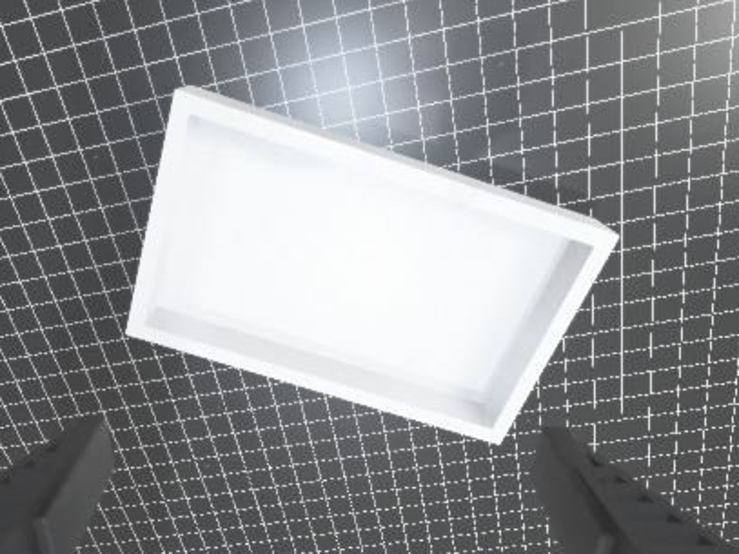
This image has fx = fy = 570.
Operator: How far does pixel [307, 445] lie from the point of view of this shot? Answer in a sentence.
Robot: It's 291 mm away.
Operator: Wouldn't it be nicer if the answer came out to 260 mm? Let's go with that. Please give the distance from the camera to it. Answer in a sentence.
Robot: The camera is 291 mm from pixel [307, 445].
